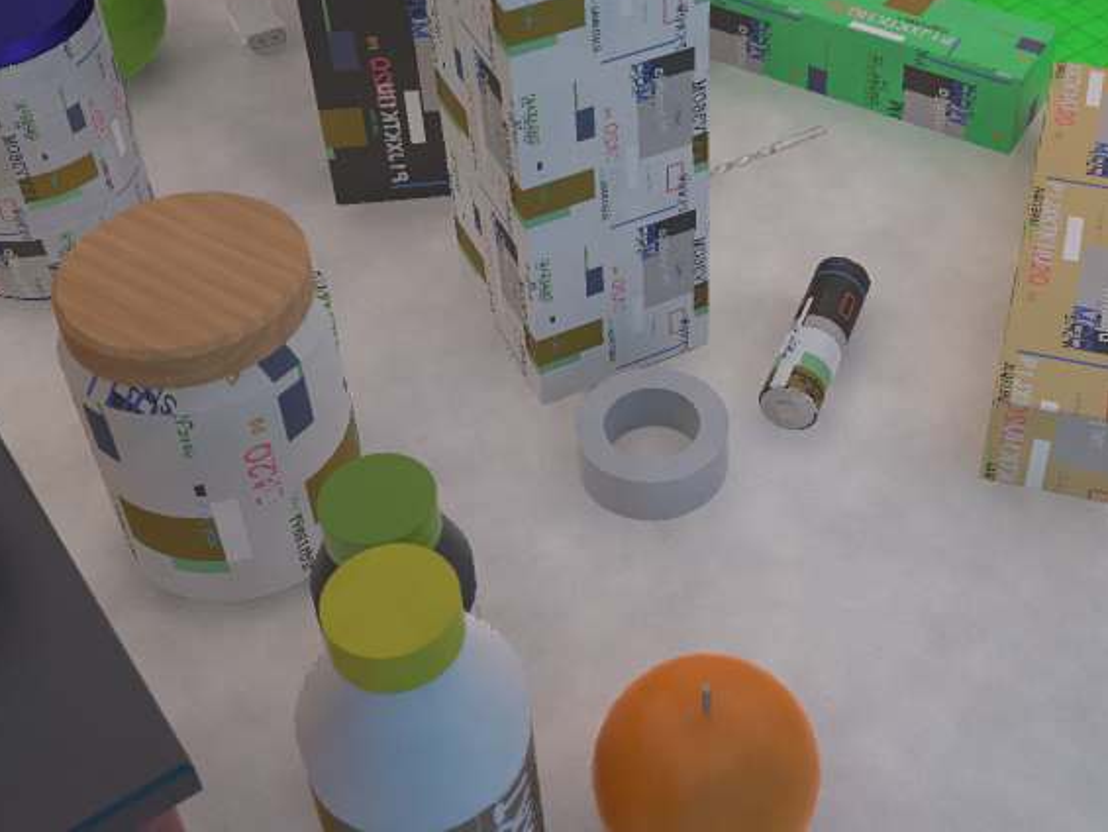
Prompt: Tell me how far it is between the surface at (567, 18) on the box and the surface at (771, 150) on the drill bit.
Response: around 8 inches

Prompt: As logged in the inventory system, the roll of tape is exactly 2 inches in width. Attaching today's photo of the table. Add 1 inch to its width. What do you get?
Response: 3 inches

